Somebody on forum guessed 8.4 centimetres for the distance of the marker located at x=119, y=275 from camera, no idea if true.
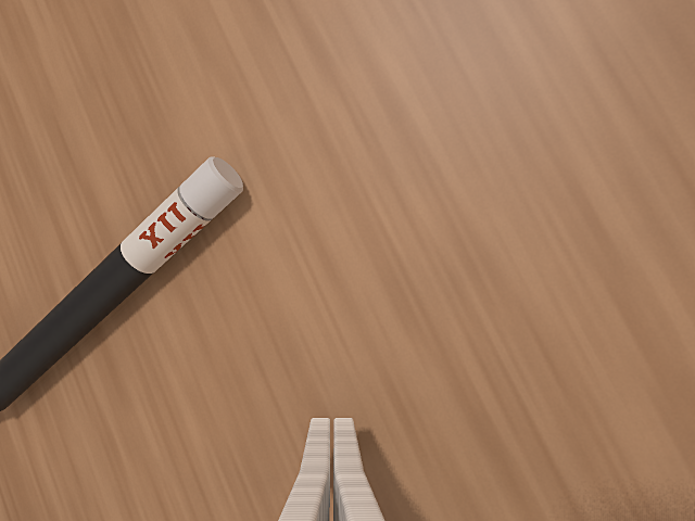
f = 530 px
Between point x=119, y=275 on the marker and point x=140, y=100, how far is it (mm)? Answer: 60 mm
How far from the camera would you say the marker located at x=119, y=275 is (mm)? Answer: 165 mm
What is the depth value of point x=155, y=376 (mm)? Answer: 176 mm
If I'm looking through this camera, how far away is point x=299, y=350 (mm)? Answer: 157 mm
